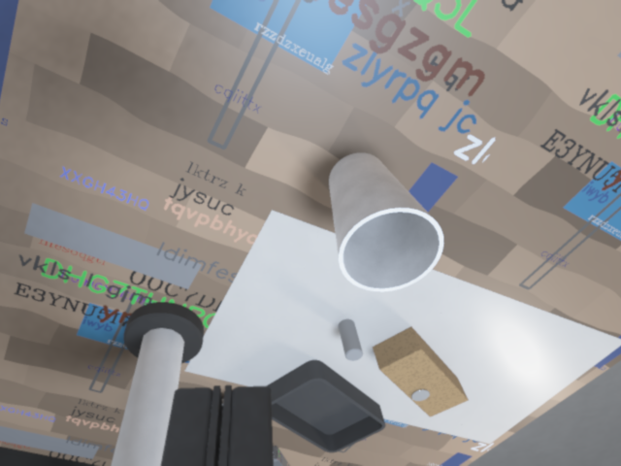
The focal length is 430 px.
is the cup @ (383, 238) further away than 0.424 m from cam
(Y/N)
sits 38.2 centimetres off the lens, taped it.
N.
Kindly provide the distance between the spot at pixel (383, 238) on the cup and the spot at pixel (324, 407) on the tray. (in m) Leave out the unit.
0.342
